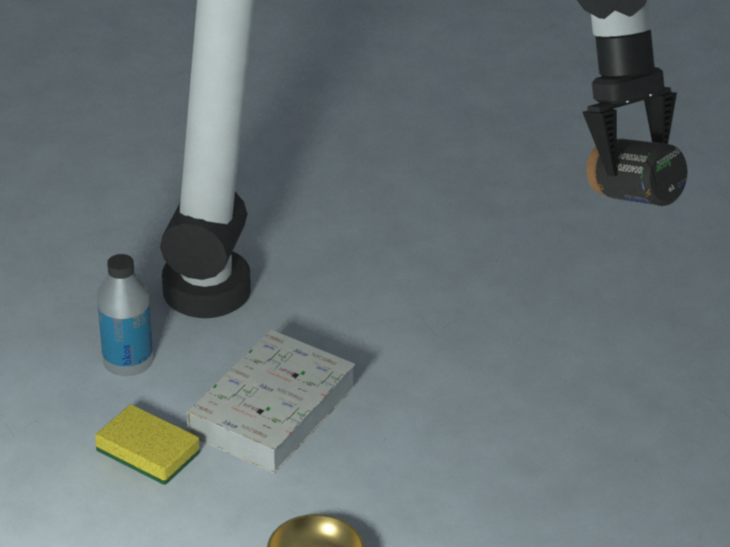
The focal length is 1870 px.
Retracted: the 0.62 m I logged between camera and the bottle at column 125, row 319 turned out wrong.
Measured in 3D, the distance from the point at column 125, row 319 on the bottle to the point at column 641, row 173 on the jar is 0.6 m.
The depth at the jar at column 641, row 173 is 2 m.
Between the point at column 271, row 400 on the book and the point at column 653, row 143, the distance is 0.51 m.
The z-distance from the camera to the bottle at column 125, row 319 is 2.13 m.
